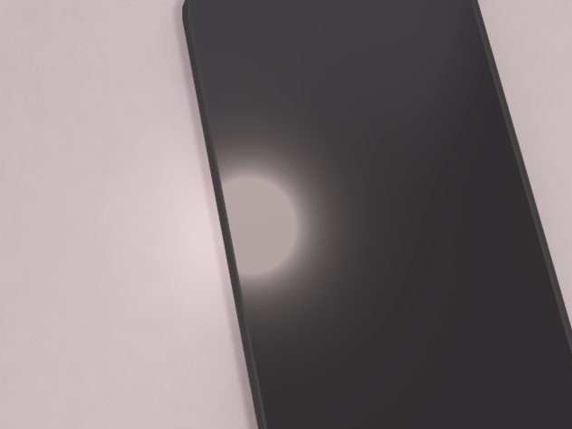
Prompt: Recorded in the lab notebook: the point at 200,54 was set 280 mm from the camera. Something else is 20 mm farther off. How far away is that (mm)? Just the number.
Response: 300

